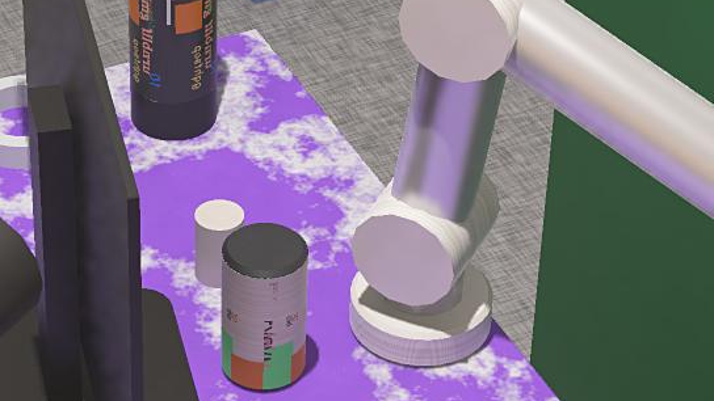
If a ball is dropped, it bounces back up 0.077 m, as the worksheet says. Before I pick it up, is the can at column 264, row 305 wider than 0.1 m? No
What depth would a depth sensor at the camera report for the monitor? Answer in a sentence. The depth at the monitor is 2.08 m.
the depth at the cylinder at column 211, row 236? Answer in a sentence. The range from the camera to the cylinder at column 211, row 236 is 2.27 m.
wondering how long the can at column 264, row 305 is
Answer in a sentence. Along its longest axis, the can at column 264, row 305 measures 0.13 m.
